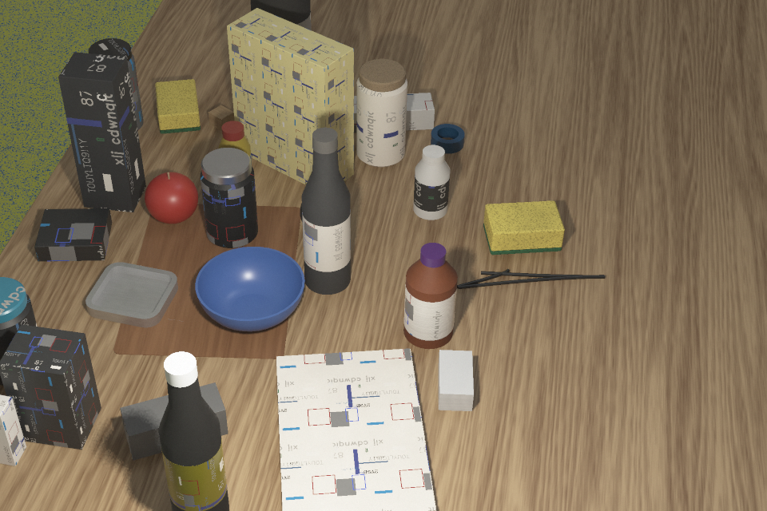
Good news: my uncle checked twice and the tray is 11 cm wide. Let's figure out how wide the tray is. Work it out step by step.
Actual size ≈ 11.0 cm (given)
Answer: 11.0 cm
